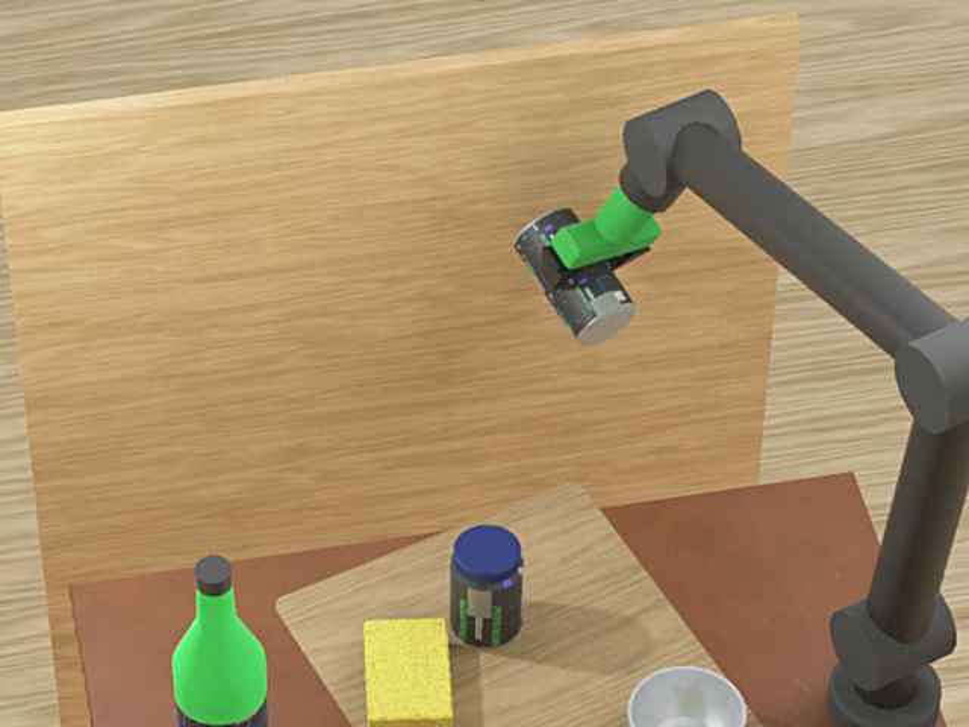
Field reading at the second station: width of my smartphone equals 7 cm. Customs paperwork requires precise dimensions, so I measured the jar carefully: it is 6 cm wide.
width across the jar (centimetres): 6
